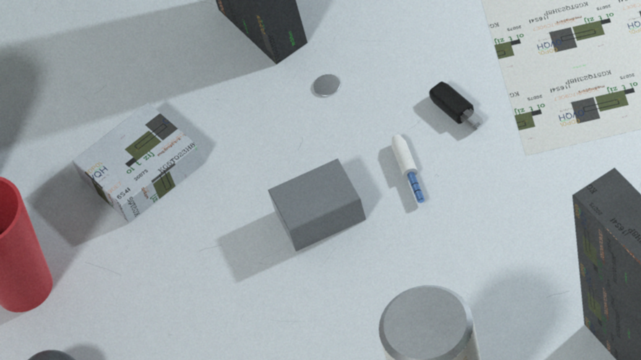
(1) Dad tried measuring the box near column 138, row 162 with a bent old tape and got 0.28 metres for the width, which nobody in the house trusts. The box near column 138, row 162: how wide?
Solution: 0.09 metres.
